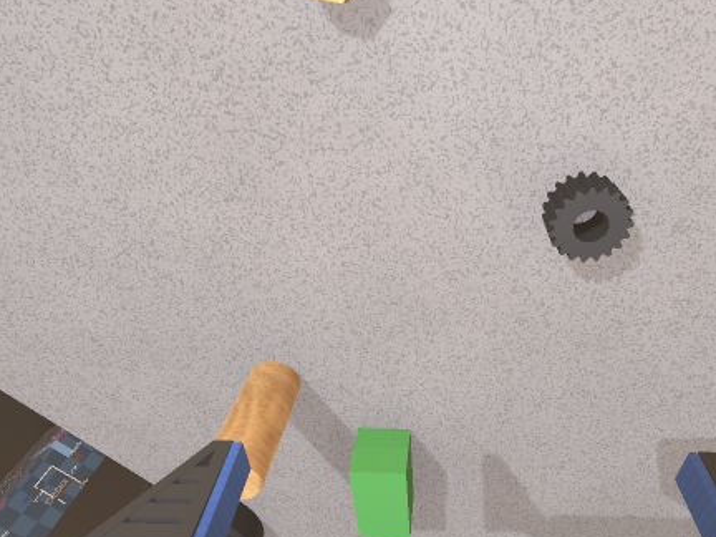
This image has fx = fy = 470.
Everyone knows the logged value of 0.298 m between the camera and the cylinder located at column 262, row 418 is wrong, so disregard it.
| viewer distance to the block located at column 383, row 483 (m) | 0.243 |
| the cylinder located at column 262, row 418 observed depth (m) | 0.218 |
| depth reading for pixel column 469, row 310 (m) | 0.212 |
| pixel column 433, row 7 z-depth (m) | 0.153 |
